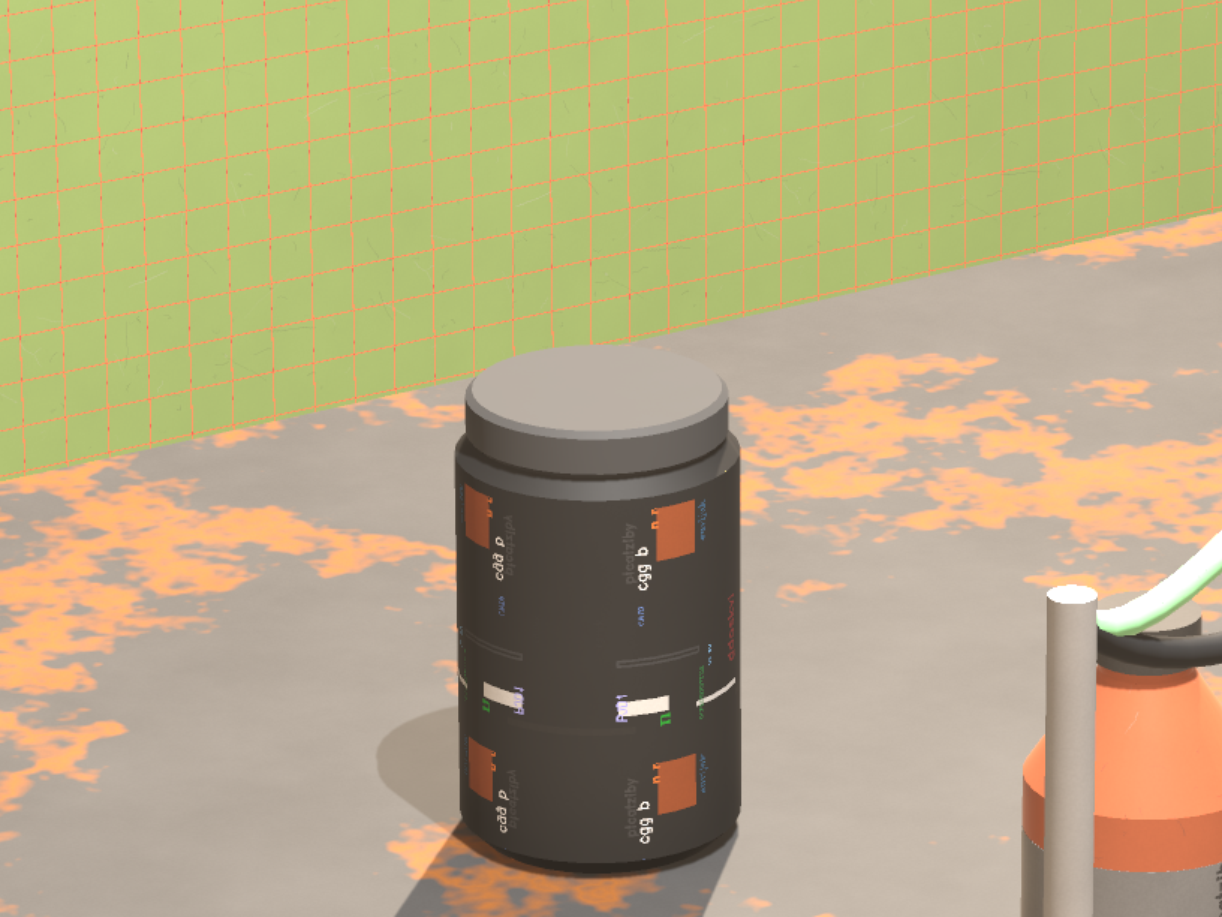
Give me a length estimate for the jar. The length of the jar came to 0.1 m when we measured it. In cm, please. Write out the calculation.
Actual span = 10.0 cm (as stated)
Answer: 10.0 cm
